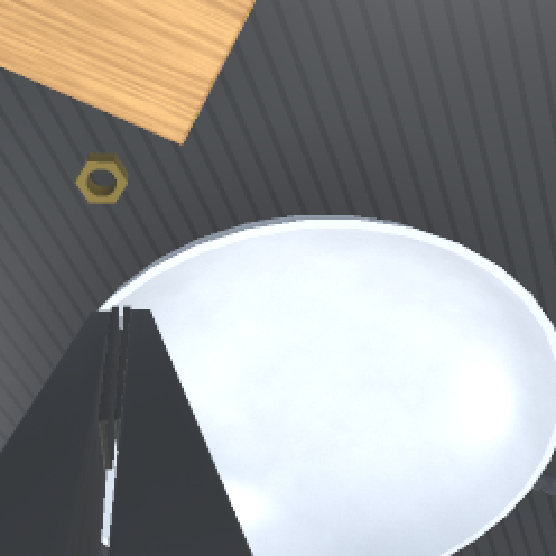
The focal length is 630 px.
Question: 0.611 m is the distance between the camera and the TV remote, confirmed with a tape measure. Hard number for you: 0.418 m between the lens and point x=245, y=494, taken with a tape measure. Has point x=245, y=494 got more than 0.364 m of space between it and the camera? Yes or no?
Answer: yes

